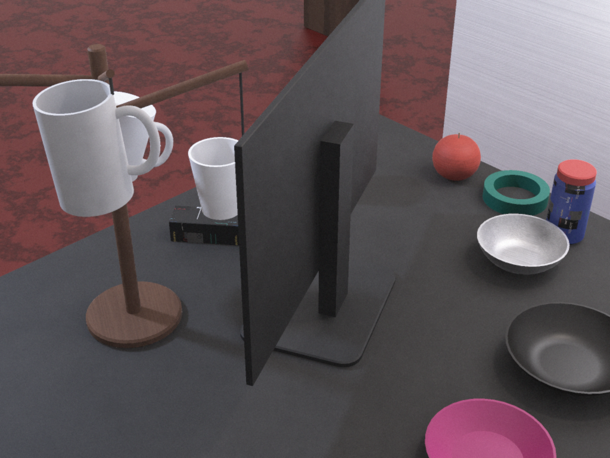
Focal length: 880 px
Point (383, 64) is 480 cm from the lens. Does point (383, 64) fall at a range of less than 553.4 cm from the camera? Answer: Yes
